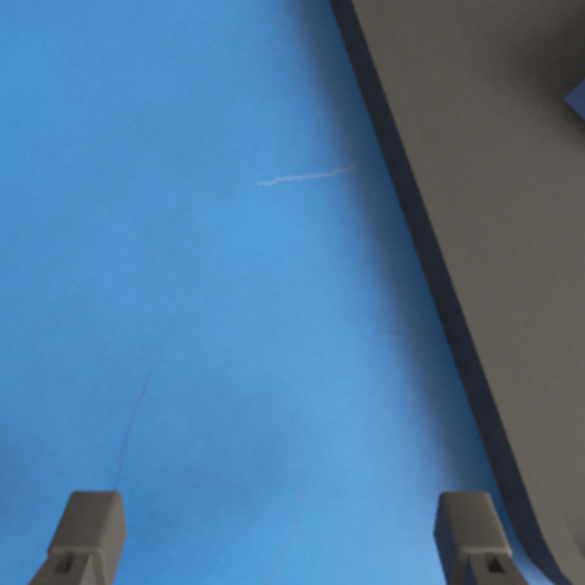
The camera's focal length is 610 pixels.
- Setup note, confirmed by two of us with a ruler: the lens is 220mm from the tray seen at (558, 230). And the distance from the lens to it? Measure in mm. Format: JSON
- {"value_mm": 220}
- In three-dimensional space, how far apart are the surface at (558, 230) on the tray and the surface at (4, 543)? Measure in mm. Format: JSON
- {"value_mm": 206}
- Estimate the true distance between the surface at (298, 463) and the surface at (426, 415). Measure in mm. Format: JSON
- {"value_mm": 45}
